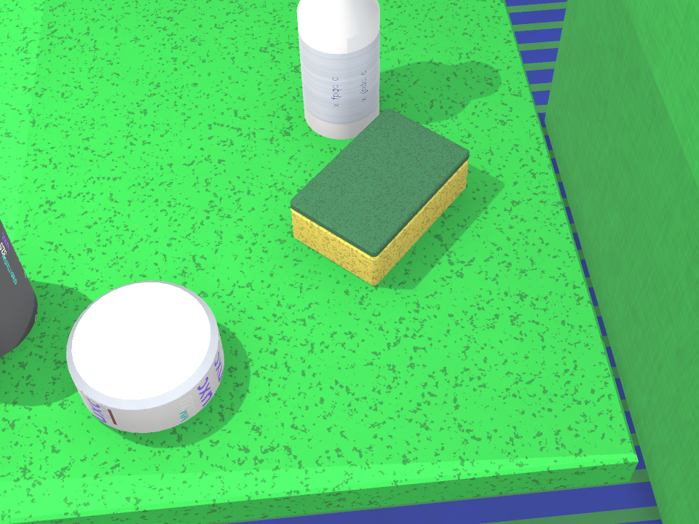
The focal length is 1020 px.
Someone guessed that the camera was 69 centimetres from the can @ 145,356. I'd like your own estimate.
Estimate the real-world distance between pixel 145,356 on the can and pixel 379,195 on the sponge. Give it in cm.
17.2
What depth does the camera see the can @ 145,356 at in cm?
56
